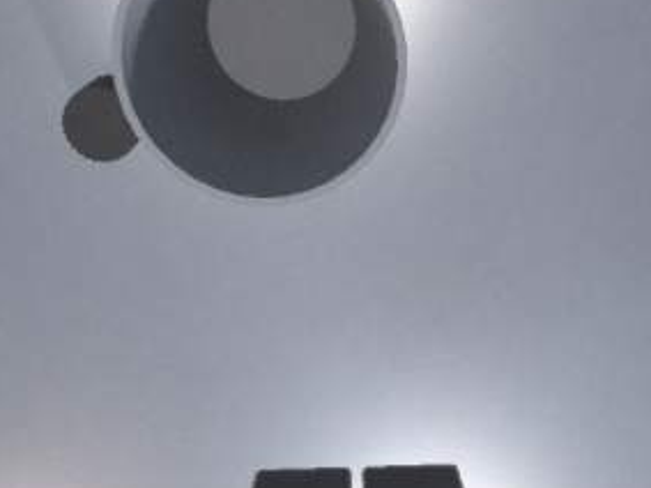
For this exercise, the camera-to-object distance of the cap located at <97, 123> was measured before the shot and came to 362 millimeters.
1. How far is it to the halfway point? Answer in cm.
That would be 18.1 centimeters.
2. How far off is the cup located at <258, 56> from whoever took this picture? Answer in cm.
That's 37.2 centimeters.
